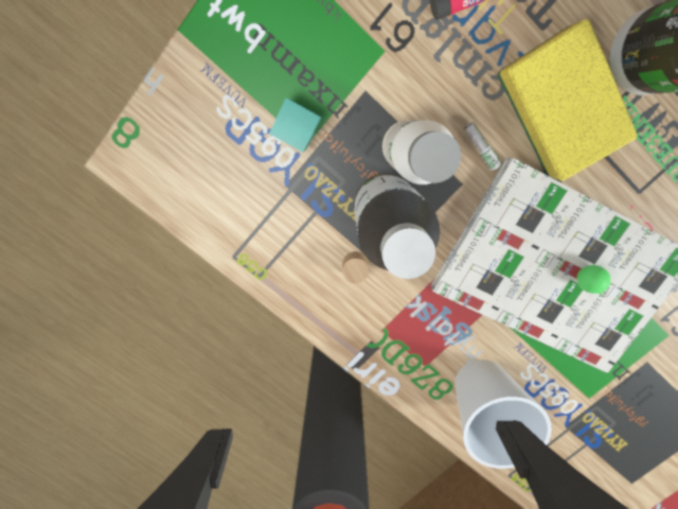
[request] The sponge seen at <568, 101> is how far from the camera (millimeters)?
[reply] 331 millimetres.
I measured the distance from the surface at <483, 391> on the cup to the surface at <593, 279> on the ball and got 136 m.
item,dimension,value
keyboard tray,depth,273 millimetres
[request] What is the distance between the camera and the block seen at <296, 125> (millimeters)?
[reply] 335 millimetres.
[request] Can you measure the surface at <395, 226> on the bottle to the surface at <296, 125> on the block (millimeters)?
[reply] 138 millimetres or so.
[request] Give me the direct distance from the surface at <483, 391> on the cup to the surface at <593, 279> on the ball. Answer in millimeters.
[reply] About 136 millimetres, going by the photo. Is 136 m a typo?
